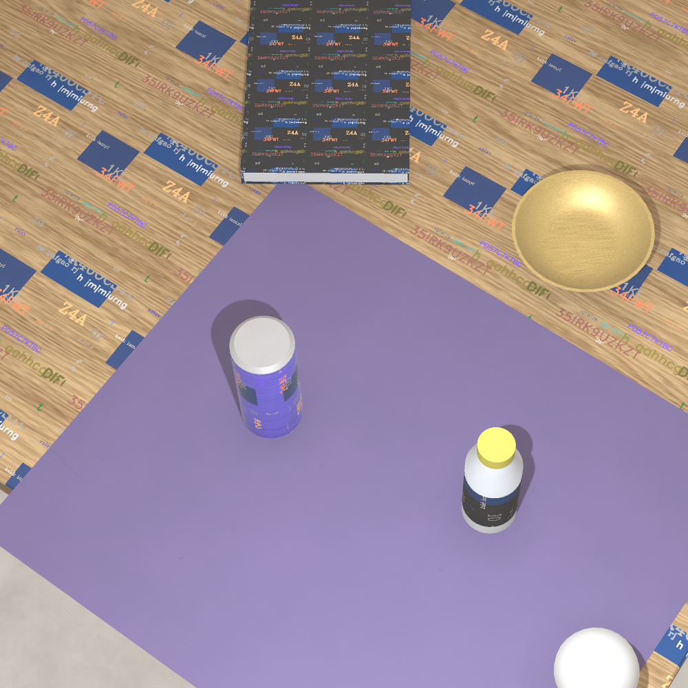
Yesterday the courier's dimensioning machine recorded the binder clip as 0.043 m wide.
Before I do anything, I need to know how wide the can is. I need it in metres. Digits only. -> 0.05
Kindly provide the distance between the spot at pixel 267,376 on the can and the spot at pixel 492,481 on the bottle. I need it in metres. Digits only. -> 0.2
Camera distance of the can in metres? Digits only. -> 1.41
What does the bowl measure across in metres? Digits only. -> 0.13
